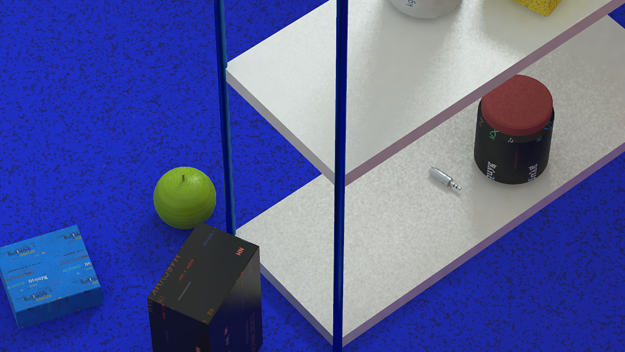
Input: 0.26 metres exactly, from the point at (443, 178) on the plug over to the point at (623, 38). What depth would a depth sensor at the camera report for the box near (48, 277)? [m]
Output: Along the camera's viewing axis, the box near (48, 277) is 1.94 metres out.
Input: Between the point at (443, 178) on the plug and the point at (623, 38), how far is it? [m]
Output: A string stretched from the point at (443, 178) on the plug to the point at (623, 38) would measure 0.26 metres.
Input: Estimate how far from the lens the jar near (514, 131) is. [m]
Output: The depth at the jar near (514, 131) is 1.96 metres.
